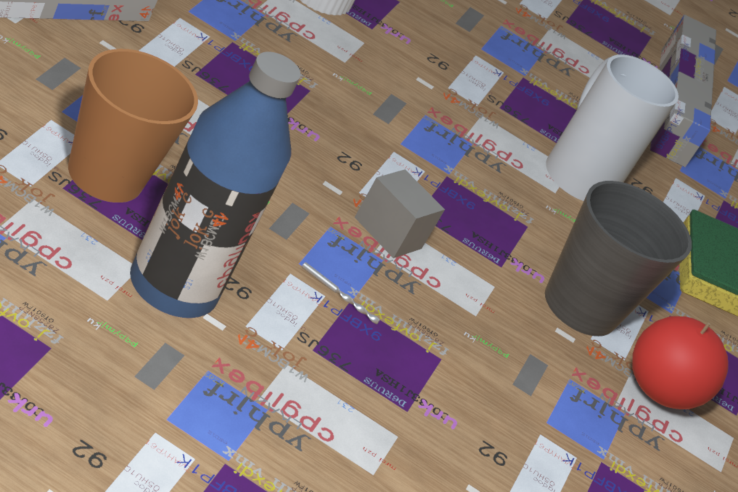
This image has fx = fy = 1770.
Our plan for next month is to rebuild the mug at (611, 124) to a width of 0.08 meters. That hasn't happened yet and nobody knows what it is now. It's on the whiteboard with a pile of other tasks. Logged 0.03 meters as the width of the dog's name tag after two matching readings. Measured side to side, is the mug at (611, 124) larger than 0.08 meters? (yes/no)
no
